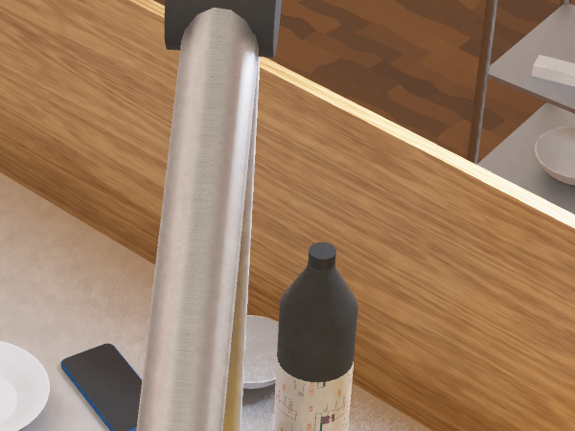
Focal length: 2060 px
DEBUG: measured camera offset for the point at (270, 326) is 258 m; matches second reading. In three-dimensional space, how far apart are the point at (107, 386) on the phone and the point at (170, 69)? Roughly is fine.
41cm

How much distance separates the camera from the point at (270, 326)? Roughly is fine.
About 258cm, going by the photo. Is 258 m a typo?

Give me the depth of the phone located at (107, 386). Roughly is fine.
251cm

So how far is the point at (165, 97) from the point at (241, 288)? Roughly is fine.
76cm

